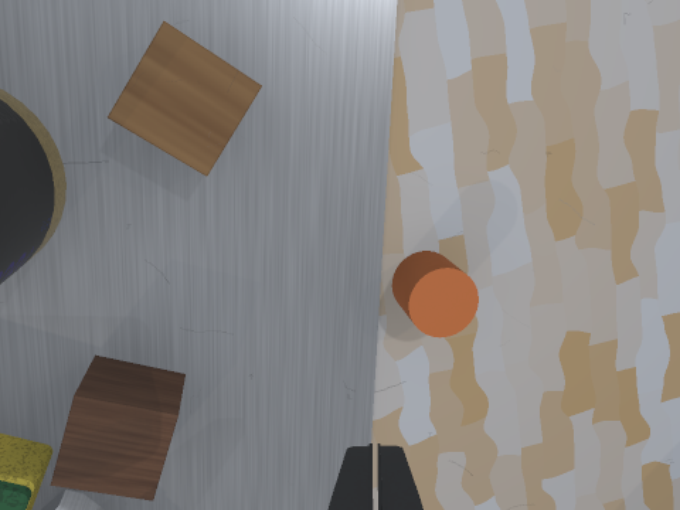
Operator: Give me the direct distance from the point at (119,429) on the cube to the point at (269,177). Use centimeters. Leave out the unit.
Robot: 9.9
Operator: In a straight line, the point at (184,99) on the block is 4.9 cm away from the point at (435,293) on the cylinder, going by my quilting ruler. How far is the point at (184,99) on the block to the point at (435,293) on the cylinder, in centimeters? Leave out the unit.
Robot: 4.9
